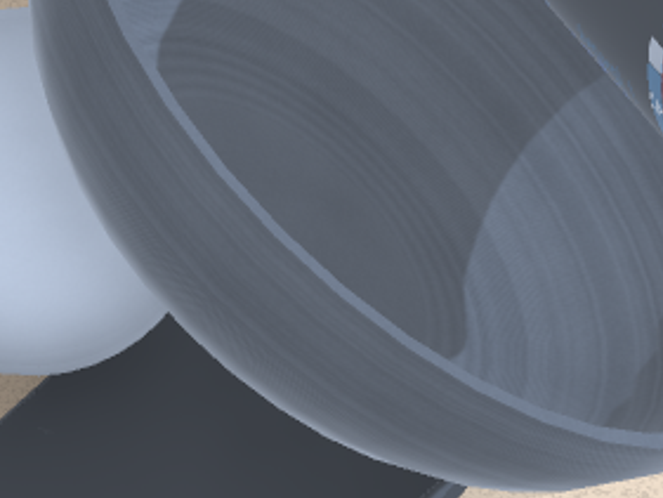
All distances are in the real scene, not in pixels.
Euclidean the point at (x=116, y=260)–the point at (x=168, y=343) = 4.5 centimetres
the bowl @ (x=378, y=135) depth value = 80 centimetres
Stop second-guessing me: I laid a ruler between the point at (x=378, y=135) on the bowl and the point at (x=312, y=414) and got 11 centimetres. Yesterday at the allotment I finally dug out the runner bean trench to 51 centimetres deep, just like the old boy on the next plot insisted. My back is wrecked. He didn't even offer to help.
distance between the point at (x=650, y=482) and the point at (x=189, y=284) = 9.5 centimetres
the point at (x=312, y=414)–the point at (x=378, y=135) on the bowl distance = 11 centimetres
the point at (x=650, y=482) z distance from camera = 64.4 centimetres
